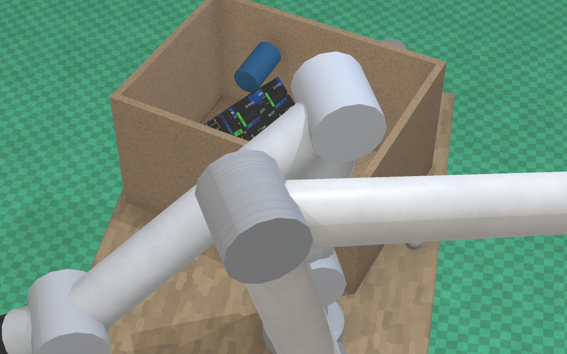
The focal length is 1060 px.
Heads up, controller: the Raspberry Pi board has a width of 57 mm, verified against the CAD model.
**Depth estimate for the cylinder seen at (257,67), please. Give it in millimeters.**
1647 mm.

